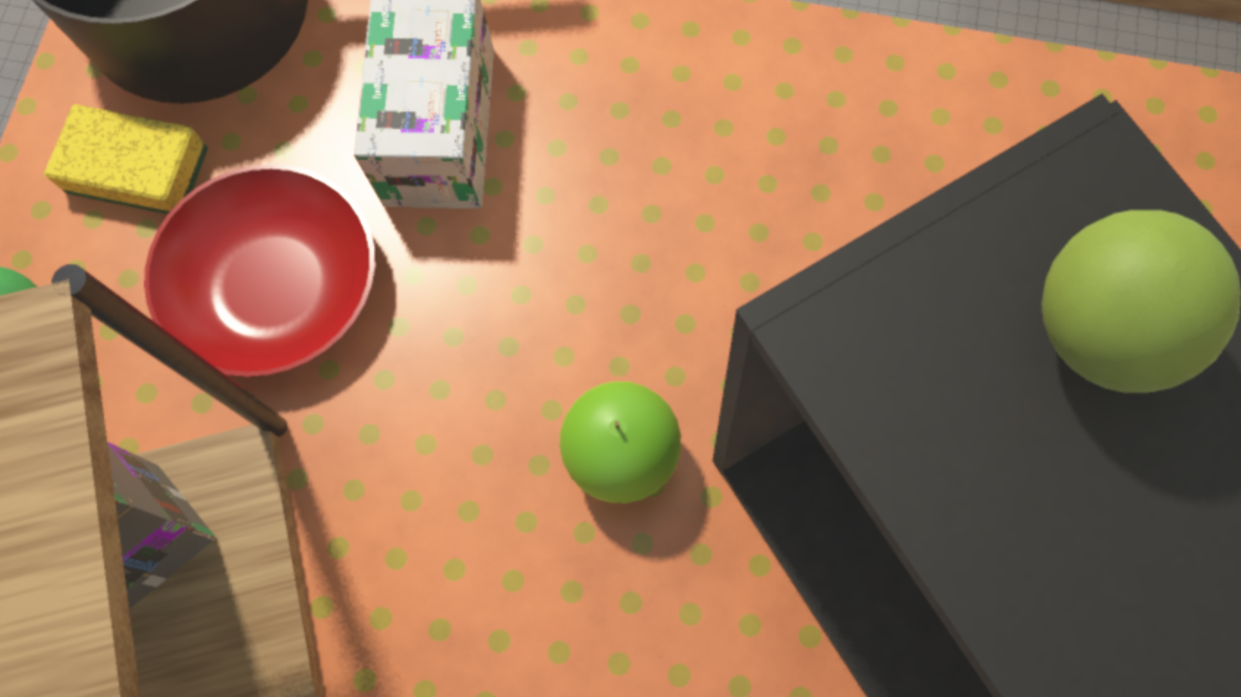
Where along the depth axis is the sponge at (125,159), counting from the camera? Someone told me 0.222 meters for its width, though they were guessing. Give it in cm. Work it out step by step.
Real span ≈ 6.1 cm
Opposite edges: (117, 202), (134, 116)
Apparent span = √((134 - 117)² + (202 - 116)²) = 88 px
Focal length ≈ 1050 px
Depth = focal length · real span / apparent span = 1050 · 6.1 / 88 = 72.8 cm
